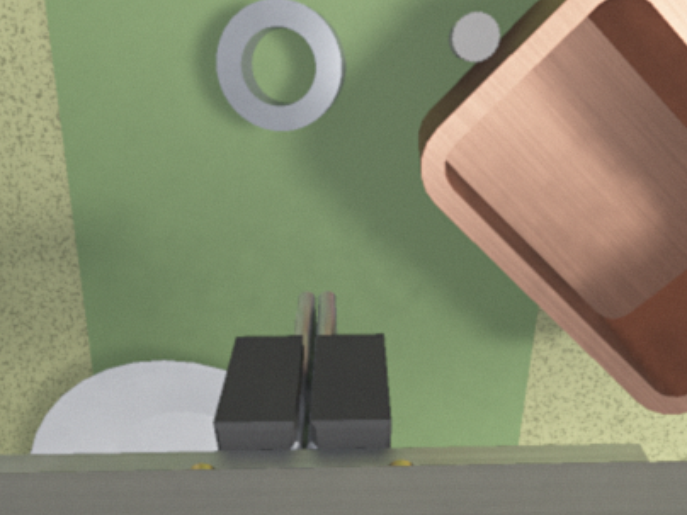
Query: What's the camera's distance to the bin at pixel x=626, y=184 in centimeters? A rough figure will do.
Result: 26
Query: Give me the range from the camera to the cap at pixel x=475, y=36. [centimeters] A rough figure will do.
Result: 23
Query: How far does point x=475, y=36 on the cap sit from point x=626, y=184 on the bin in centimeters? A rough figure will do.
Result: 10
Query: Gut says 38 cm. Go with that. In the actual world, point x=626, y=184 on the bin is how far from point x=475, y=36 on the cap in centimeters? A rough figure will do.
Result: 10
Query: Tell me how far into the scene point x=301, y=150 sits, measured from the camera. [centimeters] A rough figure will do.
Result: 28
